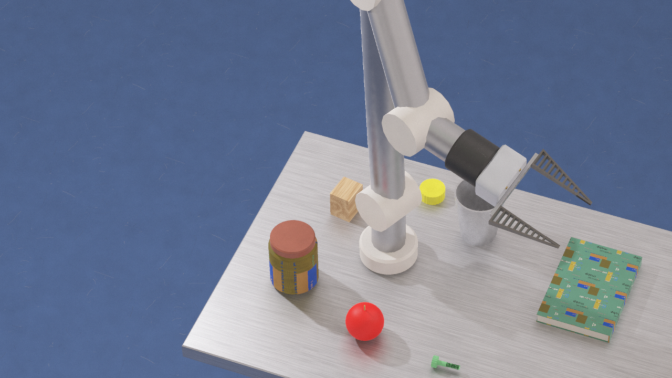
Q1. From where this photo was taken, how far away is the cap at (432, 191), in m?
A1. 3.83 m

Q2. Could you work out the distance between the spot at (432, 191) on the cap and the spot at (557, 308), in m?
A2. 0.32 m

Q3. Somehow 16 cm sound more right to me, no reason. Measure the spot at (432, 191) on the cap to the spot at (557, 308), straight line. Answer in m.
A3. 0.32 m

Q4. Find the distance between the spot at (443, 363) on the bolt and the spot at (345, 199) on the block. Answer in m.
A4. 0.36 m

